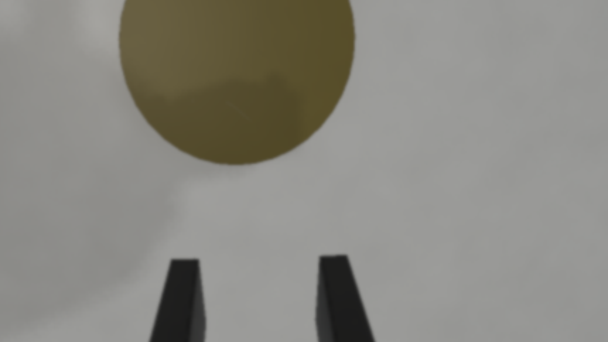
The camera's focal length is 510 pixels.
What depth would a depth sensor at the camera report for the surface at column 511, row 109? 28.5 cm
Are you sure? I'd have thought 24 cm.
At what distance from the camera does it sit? 28.5 cm
